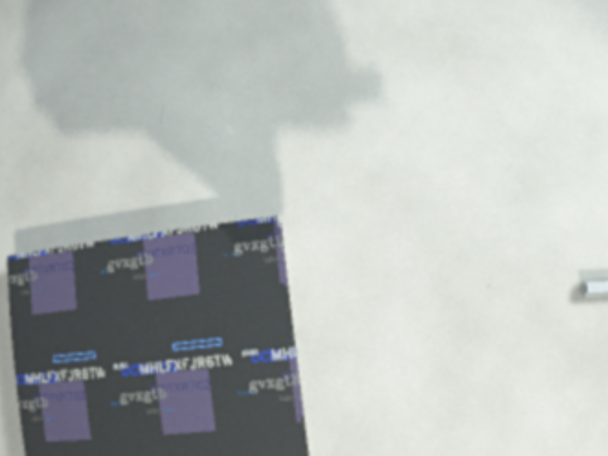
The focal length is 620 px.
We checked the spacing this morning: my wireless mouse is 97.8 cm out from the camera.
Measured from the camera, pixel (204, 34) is 28 cm away.
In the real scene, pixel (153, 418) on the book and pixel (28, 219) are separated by 11.2 cm, point to point.
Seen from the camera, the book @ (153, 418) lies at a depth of 23.4 cm.
